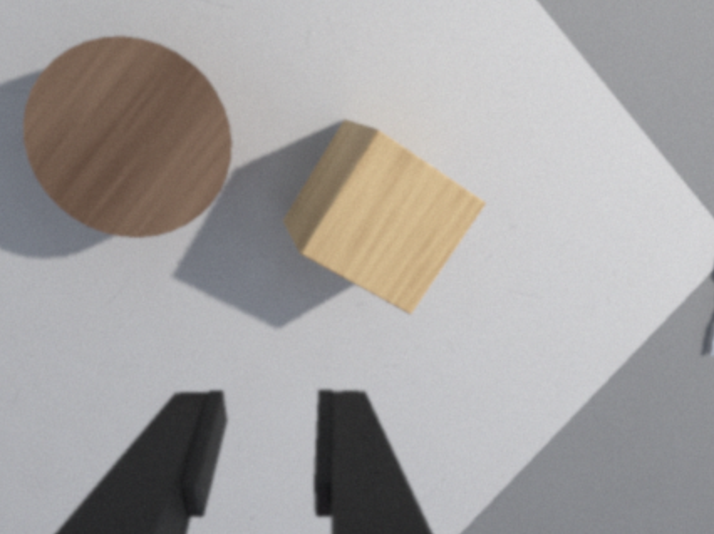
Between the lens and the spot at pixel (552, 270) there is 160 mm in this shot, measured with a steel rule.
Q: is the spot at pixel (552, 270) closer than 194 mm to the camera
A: Yes
